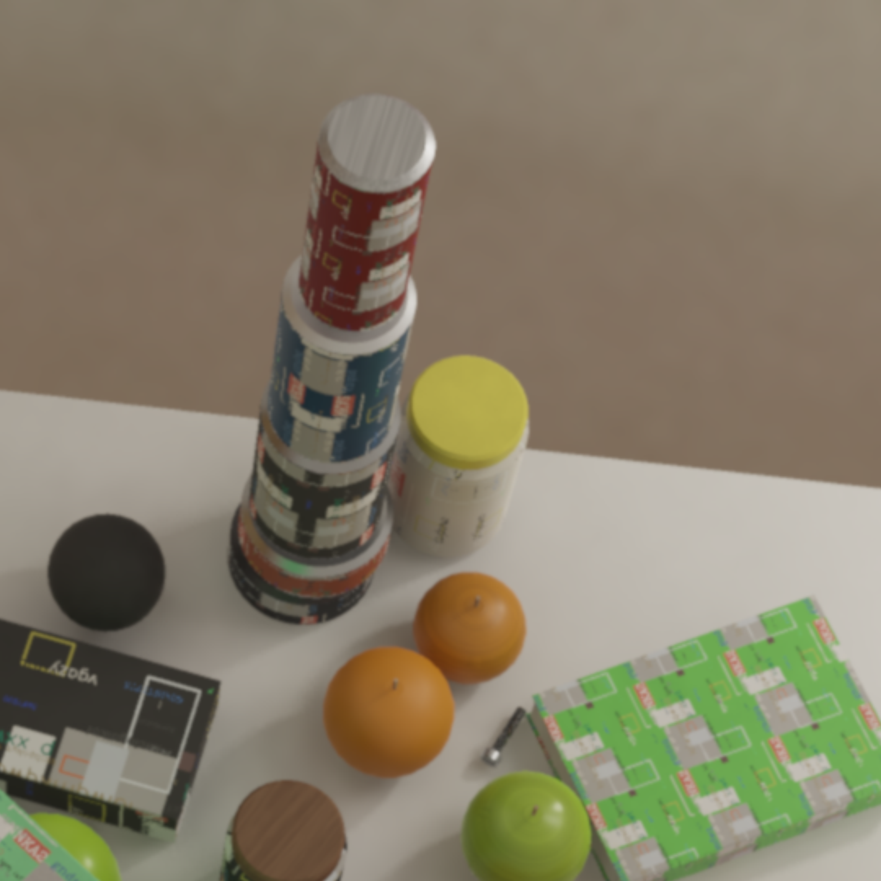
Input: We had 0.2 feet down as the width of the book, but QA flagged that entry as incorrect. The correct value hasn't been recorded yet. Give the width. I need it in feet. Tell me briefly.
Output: Just about 0.6 feet.
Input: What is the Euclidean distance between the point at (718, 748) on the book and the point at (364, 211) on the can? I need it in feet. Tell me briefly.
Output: 1.5 feet
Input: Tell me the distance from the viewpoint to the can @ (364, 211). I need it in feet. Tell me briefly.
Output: The can @ (364, 211) sits about 4.9 feet away.
